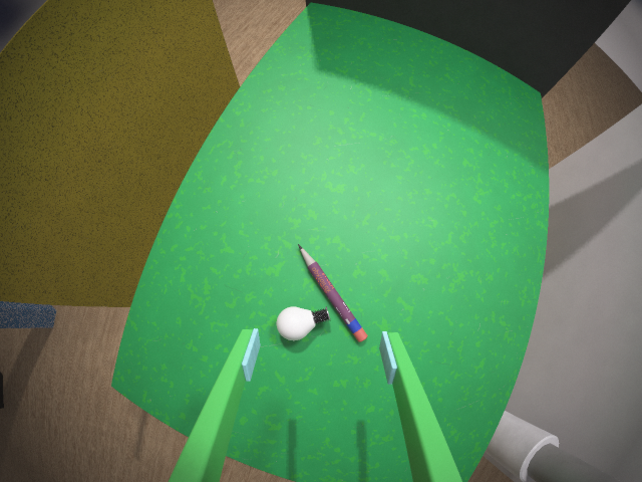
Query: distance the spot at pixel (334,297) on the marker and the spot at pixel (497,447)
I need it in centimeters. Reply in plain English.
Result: Taking depth into account, the spot at pixel (334,297) on the marker and the spot at pixel (497,447) are 40.9 cm apart.
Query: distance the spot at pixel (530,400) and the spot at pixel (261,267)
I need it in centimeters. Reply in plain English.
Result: The segment joining the spot at pixel (530,400) and the spot at pixel (261,267) has a length of 61.6 cm.
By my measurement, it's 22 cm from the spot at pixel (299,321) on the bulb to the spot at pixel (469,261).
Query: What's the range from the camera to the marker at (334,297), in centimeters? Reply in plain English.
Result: The scene depth at the marker at (334,297) is 28.3 cm.
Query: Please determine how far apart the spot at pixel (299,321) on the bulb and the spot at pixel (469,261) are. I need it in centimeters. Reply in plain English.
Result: Straight-line distance, the spot at pixel (299,321) on the bulb to the spot at pixel (469,261): 22 cm.
